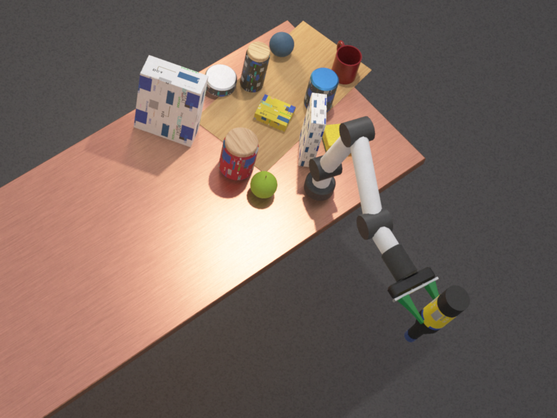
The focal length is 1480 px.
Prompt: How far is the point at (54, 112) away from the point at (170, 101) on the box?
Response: About 0.99 m

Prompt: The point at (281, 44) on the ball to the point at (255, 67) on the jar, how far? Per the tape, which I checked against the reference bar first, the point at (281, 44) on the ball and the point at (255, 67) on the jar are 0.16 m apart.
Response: 0.16 m

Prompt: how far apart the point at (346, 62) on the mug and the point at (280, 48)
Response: About 0.19 m

